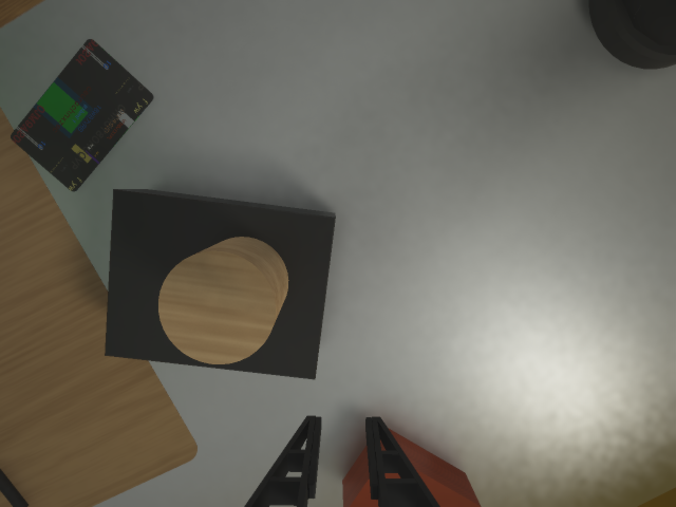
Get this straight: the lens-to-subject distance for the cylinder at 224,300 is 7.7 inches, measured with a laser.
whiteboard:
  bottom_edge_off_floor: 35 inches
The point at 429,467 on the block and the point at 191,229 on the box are 8.8 inches apart.
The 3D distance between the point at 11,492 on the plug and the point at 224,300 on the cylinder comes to 10.7 inches.
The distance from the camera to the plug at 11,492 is 12.5 inches.
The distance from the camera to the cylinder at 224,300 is 7.7 inches.
